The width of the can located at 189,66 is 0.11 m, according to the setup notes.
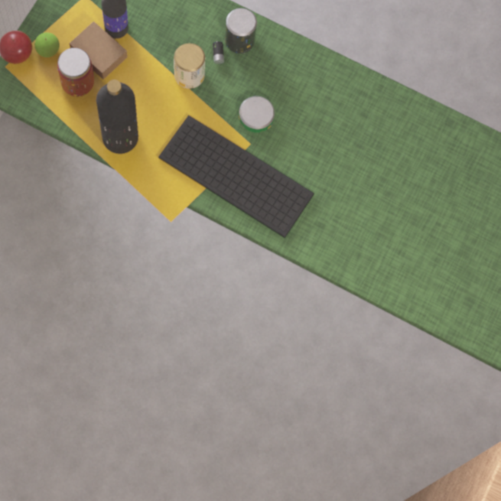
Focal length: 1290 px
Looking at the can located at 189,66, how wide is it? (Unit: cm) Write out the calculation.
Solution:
Actual span = 11.0 cm, as given
No estimate is needed, so the answer is 11.0 cm.
